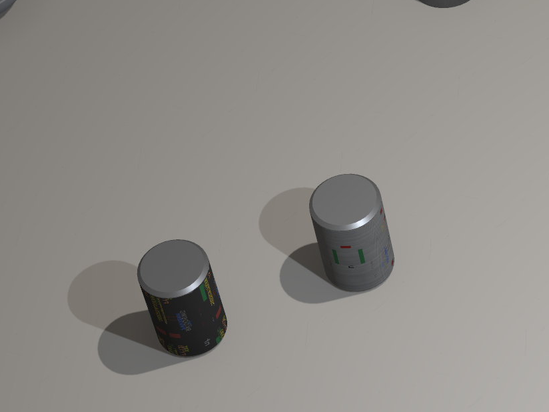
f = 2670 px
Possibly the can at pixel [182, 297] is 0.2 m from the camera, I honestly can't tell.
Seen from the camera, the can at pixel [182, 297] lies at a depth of 2.7 m.
